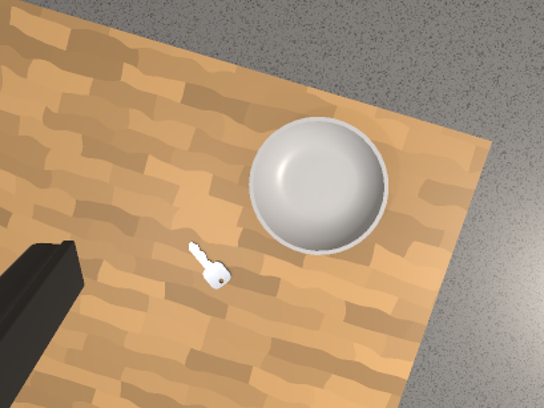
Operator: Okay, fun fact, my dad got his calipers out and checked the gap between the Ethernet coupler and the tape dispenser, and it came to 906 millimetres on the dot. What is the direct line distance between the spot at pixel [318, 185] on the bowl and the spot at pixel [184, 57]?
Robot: 137 millimetres
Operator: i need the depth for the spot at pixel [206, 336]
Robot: 420 millimetres
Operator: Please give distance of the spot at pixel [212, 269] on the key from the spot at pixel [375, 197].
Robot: 139 millimetres
